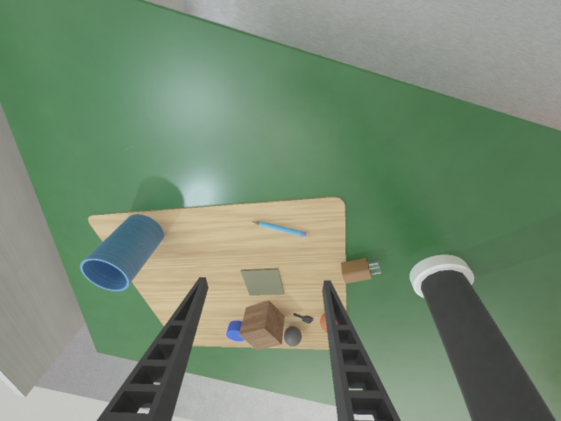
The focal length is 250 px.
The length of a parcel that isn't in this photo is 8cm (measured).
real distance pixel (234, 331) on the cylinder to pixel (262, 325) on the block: 12cm
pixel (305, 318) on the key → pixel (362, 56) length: 94cm
